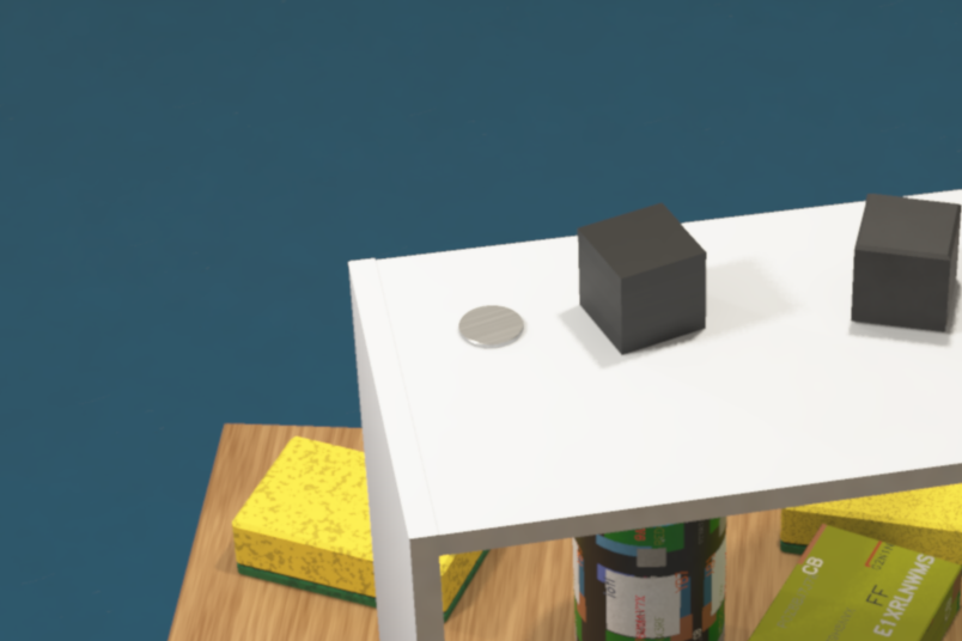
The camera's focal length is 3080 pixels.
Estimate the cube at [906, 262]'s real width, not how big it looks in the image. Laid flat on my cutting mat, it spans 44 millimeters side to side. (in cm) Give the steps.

True size = 4.4 cm (from the question)
So the width is 4.4 cm.
